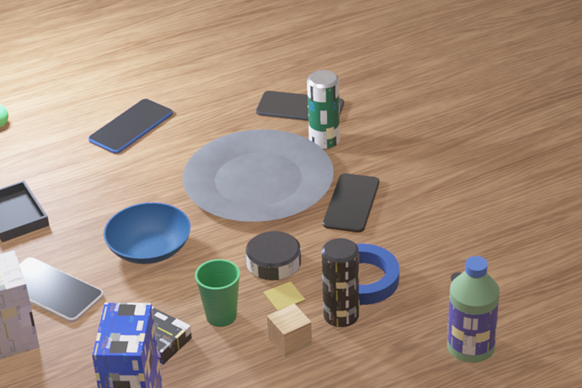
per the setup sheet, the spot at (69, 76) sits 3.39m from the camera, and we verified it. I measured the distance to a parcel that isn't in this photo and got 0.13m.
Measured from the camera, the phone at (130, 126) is 3.19m away.
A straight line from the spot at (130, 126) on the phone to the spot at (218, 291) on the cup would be 0.74m long.
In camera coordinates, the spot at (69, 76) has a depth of 3.39m.
